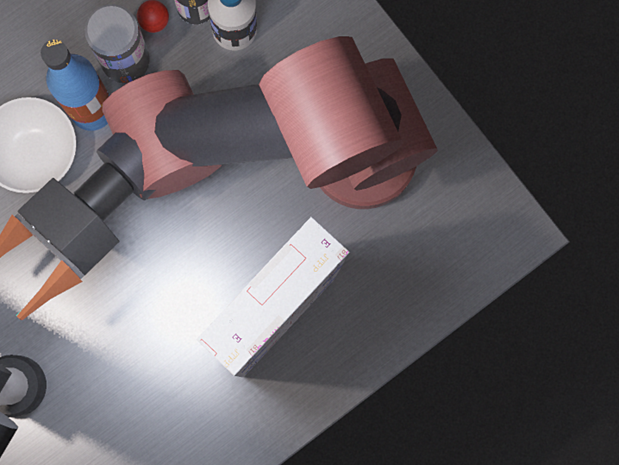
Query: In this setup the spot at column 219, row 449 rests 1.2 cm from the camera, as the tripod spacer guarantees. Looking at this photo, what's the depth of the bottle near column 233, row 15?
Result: 126.2 cm
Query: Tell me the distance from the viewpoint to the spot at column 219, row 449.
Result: About 128.4 cm, going by the photo. Is 1.2 cm a typo?
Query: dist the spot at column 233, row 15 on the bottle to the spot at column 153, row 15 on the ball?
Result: 12.7 cm
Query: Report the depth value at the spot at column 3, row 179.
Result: 129.9 cm
